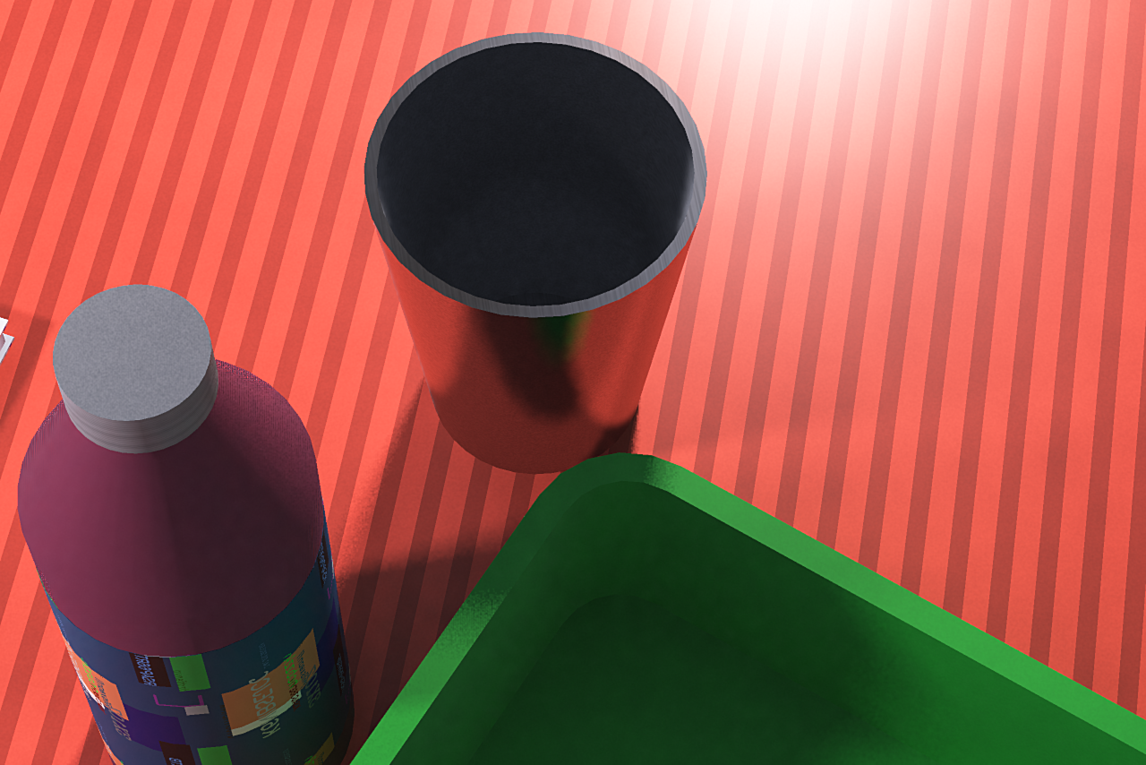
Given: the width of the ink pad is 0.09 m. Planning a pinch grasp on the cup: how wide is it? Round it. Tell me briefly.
0.08 m, roughly.
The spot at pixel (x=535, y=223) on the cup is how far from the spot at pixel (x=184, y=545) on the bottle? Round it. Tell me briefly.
Close to 0.2 m.
